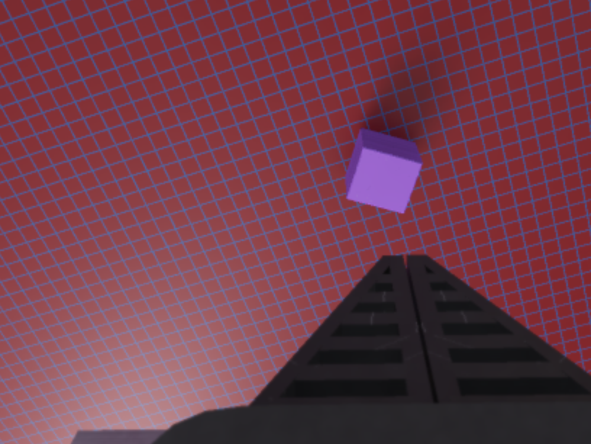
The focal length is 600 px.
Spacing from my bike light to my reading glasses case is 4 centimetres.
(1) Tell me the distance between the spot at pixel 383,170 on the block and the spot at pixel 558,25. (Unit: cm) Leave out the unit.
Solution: 10.9
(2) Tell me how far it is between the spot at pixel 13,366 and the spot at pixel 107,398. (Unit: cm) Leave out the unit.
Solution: 5.9
